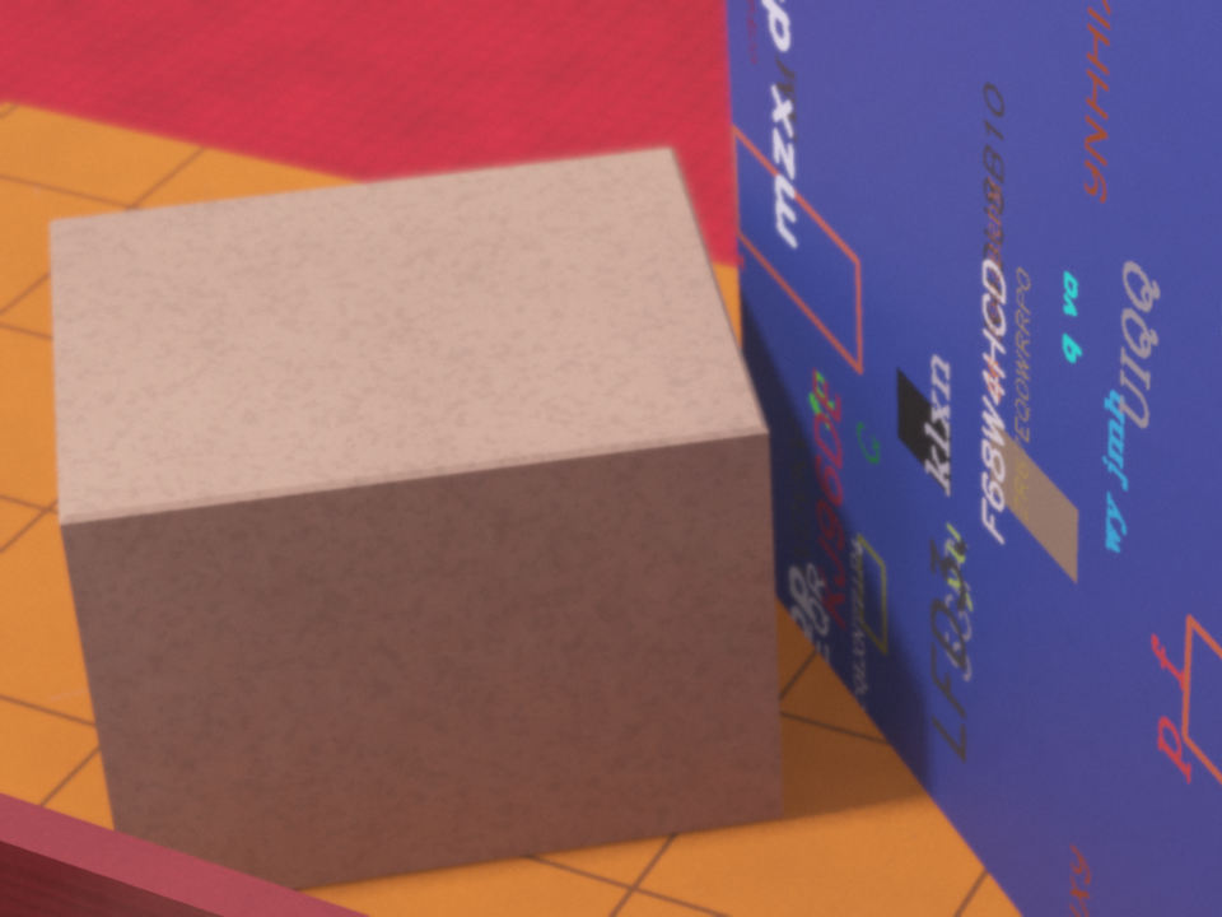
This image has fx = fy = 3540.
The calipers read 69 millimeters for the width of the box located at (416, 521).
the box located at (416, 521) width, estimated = 69 millimeters
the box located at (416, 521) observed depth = 348 millimeters
